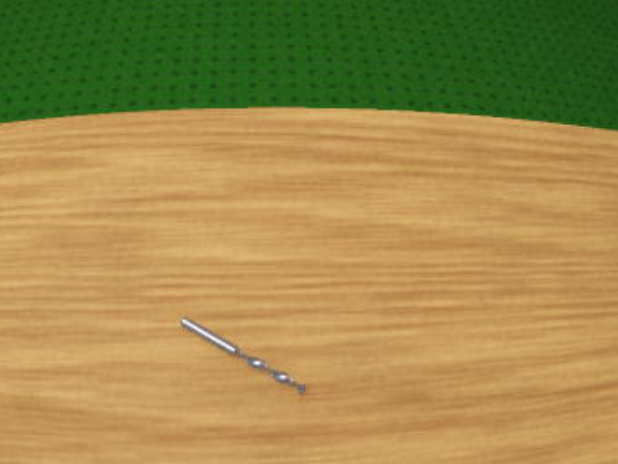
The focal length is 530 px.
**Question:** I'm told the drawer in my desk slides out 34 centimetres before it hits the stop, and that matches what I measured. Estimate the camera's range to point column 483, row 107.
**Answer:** about 144.3 centimetres

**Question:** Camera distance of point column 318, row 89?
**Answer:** about 140.3 centimetres

